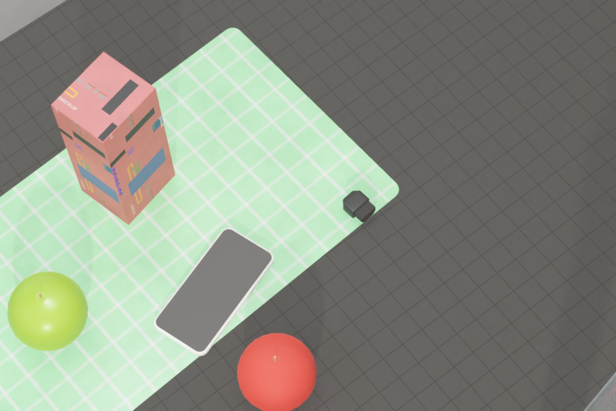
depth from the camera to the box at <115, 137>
147 cm
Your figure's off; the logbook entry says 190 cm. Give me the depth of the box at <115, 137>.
190 cm
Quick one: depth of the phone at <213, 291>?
204 cm
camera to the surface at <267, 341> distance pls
193 cm
